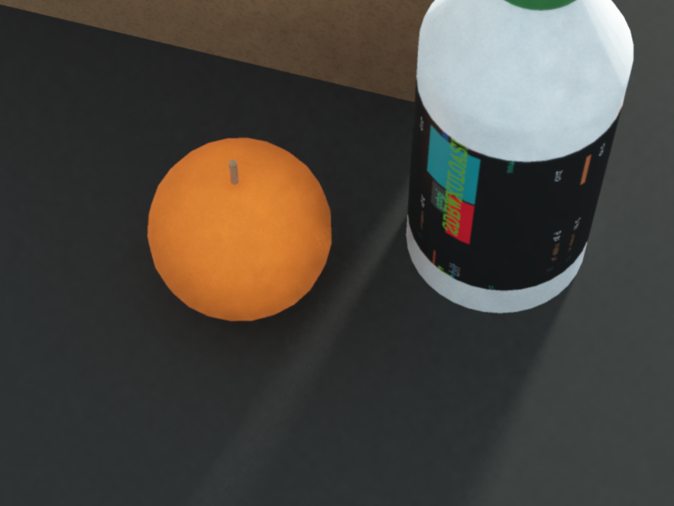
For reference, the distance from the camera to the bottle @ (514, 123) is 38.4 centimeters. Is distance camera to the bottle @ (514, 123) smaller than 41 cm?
Yes.
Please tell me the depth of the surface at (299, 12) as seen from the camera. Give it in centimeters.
48.4 cm.
